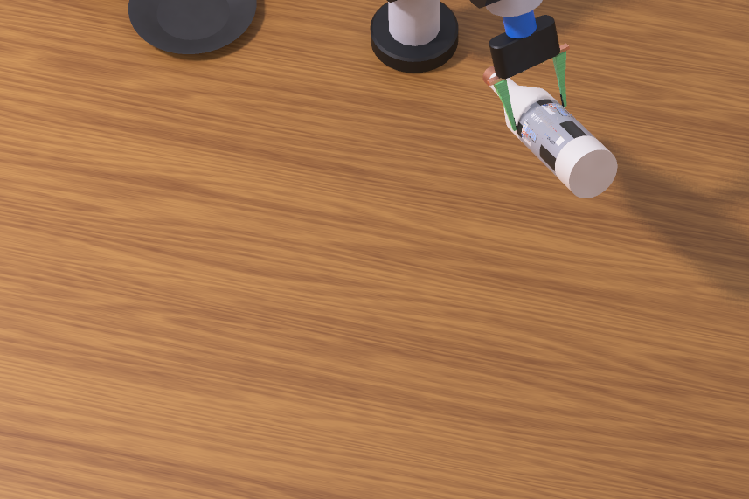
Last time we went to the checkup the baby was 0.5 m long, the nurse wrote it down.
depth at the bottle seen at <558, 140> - 3.12 m
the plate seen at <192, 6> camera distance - 3.64 m
